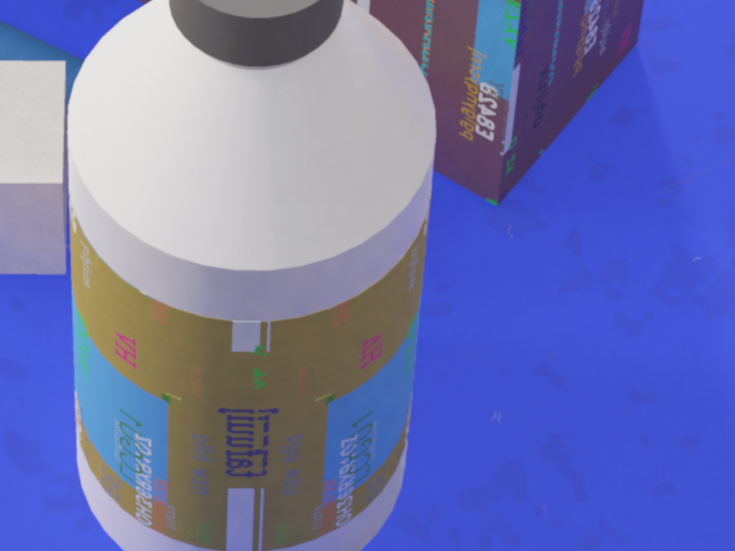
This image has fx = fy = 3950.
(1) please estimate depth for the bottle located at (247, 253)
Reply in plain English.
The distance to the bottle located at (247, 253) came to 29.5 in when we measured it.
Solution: From what you told me, 29.5 in.
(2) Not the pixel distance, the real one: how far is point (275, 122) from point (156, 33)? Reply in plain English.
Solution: 1.2 in
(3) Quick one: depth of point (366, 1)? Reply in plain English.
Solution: The camera is 34.8 in from point (366, 1).
